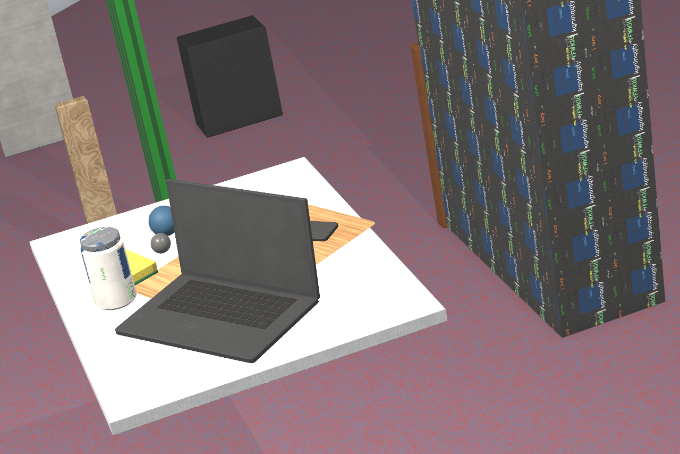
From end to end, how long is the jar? About 0.5 feet.
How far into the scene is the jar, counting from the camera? Roughly 10.3 feet from the viewpoint.
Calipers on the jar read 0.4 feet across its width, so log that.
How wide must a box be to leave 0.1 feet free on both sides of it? Going by the figure you gave, it's 0.6 feet.
